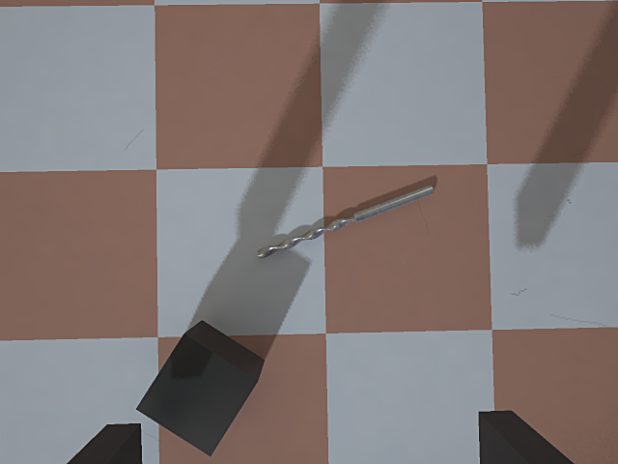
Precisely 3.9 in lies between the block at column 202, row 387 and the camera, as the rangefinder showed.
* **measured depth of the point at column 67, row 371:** 4.6 in.
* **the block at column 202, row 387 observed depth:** 3.9 in.
